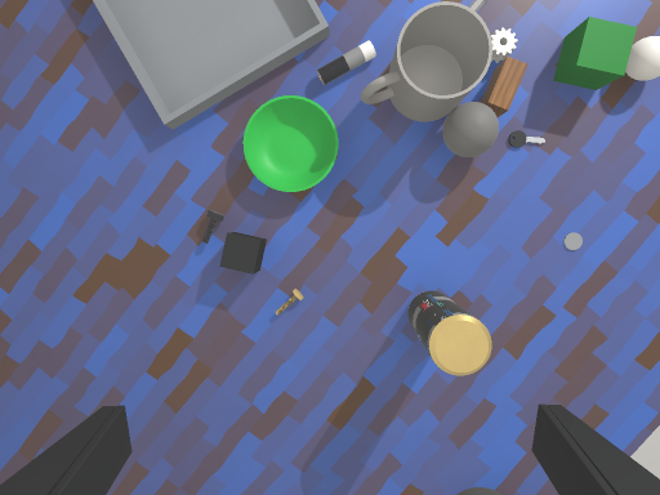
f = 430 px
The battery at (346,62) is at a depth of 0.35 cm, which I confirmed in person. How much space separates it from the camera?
That 0.35 cm doesn't fit this picture. I'd estimate 46.5 cm.
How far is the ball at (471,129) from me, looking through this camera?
Approximately 42.8 cm.
